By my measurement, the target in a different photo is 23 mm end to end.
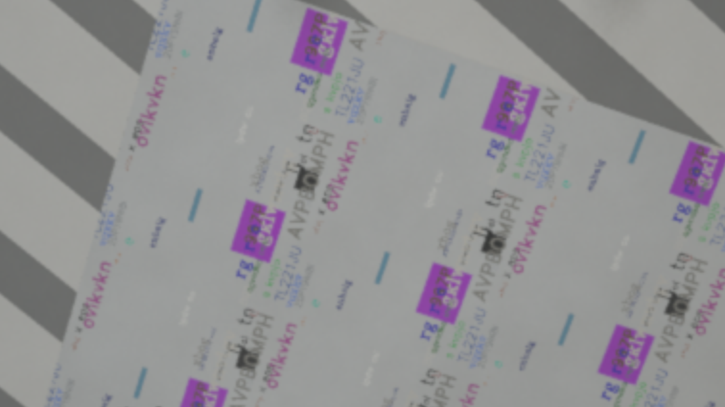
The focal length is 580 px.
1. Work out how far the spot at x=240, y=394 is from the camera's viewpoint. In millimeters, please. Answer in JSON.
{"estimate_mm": 241}
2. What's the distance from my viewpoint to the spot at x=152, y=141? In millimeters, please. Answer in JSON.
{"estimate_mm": 223}
